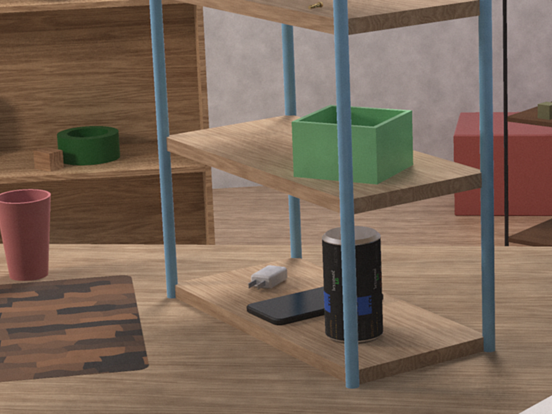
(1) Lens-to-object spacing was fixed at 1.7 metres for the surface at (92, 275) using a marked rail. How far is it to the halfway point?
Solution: 0.85 metres.
